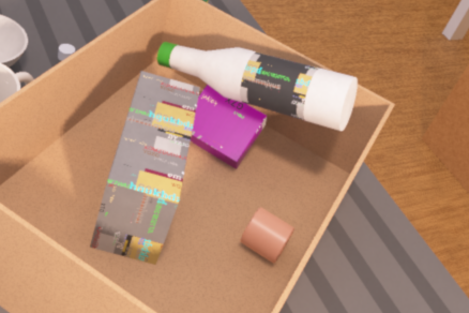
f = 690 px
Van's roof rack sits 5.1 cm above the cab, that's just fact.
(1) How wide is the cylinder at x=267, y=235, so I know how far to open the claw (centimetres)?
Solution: 4.2 cm.
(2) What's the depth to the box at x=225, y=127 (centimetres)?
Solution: 79.2 cm.
